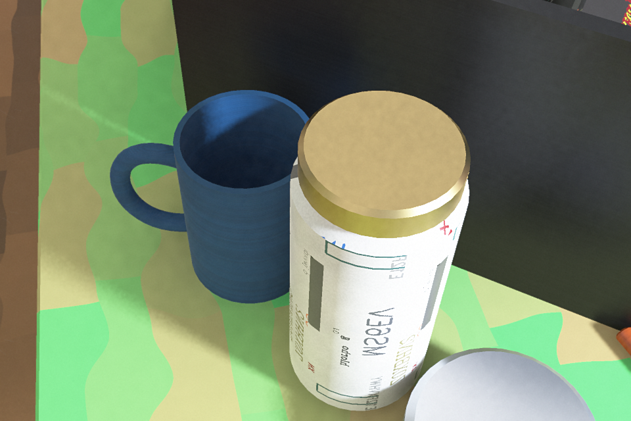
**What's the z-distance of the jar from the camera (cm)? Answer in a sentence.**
Seen from the camera, the jar lies at a depth of 27.5cm.

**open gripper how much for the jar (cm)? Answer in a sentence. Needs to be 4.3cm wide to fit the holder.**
The physical width of the jar comes out to 6.2cm.

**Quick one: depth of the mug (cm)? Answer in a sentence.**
The scene depth at the mug is 36cm.

